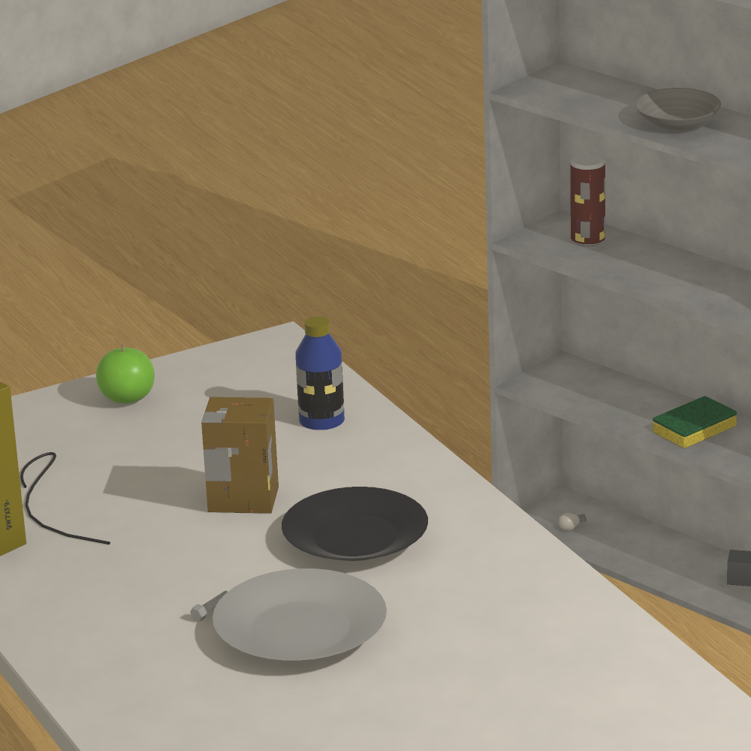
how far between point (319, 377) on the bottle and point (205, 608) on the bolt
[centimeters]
44cm
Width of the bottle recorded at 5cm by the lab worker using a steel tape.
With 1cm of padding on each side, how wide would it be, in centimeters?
7cm
